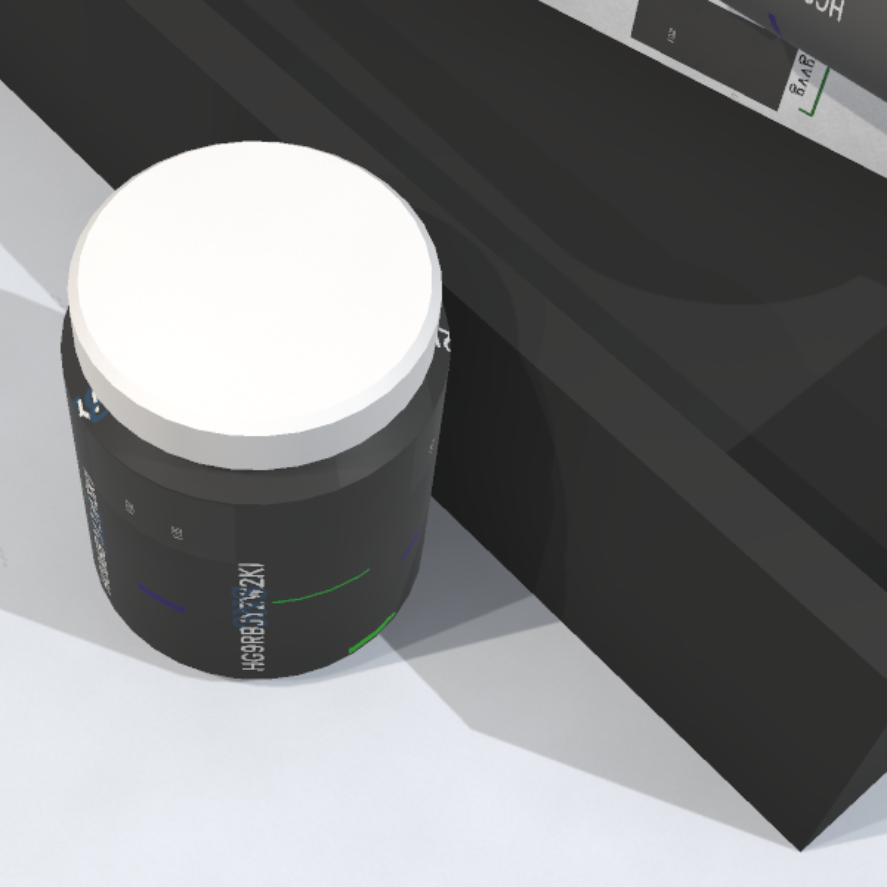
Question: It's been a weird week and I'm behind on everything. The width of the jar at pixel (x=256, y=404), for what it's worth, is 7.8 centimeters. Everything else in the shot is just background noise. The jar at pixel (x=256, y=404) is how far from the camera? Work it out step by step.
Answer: Actual size = 7.8 cm (your figure)
Edge pixels: (66, 387), (438, 431)
Size in the image = sqrt((438 - 66)^2 + (431 - 387)^2) = 375 px
Focal length ≈ 1810 px
Depth = focal length * actual size / size in the image = 1810 * 7.8 / 375 = 37.6 cm
